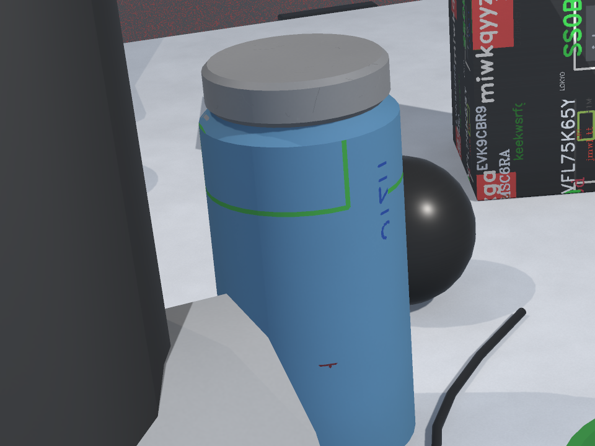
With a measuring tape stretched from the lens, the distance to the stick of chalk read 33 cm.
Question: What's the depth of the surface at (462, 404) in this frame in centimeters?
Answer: The distance from the camera to the surface at (462, 404) is 53.2 cm.

